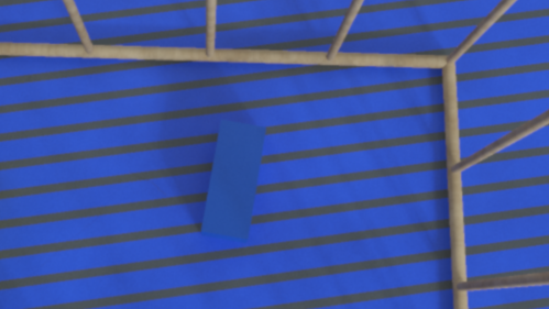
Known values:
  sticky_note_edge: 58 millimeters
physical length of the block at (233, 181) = 45 millimeters.
